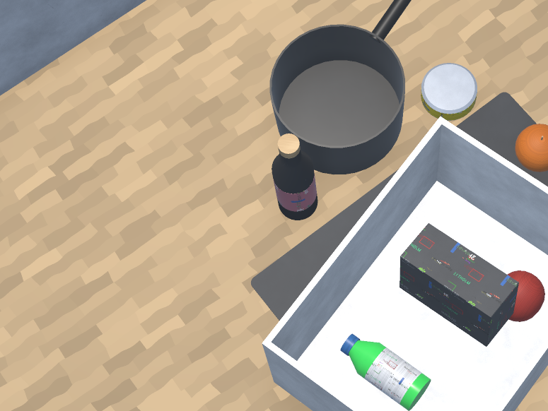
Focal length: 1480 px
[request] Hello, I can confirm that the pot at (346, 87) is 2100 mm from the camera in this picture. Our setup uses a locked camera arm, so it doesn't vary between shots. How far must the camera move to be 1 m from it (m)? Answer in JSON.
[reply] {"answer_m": 1.1}
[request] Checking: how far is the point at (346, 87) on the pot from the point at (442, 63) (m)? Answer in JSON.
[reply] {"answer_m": 0.14}
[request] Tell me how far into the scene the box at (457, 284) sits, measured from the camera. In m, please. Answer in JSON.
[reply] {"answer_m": 1.82}
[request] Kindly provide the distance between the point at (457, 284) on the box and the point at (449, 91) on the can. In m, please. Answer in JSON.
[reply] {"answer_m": 0.35}
